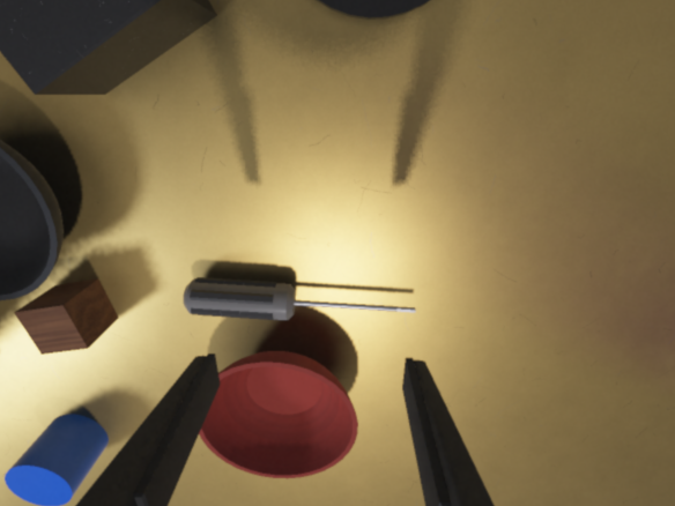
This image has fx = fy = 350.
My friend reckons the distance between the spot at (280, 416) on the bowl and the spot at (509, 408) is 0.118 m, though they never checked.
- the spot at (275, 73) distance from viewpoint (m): 0.15
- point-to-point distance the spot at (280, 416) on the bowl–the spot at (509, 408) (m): 0.151
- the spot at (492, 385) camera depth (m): 0.222
